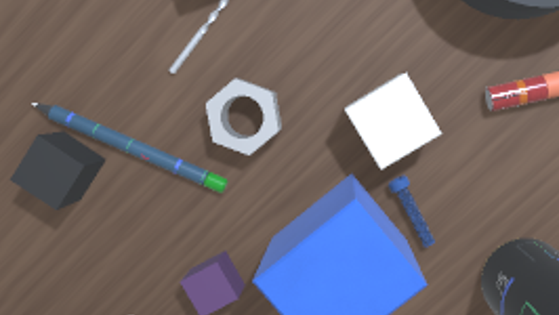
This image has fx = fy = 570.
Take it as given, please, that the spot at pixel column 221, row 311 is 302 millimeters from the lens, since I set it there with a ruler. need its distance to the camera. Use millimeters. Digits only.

302

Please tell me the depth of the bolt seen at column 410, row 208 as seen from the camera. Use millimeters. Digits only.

278

